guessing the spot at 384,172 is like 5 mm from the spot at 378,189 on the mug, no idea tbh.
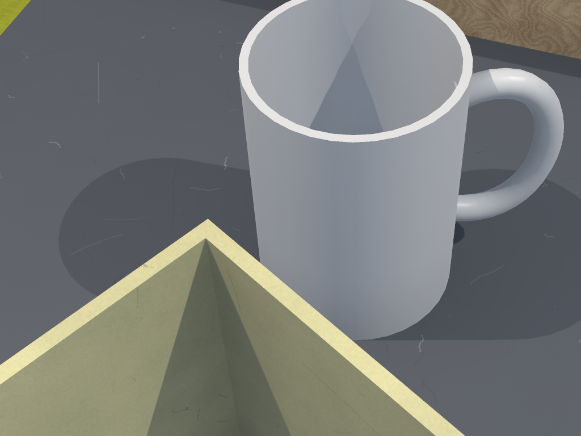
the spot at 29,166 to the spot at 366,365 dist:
256 mm.
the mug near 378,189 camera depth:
319 mm.
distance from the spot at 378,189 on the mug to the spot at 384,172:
7 mm.
